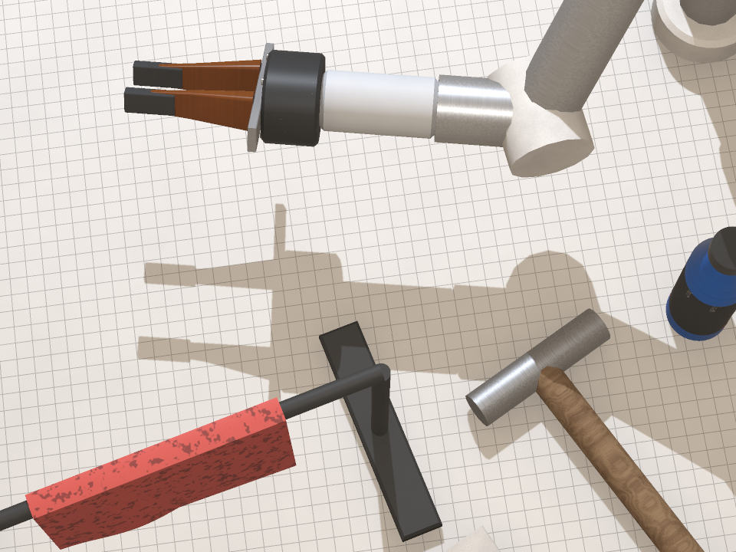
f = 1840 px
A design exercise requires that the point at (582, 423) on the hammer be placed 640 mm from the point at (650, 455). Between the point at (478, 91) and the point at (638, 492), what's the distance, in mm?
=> Around 299 mm.
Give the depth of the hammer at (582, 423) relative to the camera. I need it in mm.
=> It's about 1290 mm away.
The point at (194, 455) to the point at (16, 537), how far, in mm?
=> Around 220 mm.
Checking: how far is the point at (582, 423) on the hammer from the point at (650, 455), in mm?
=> Roughly 59 mm in a straight line.
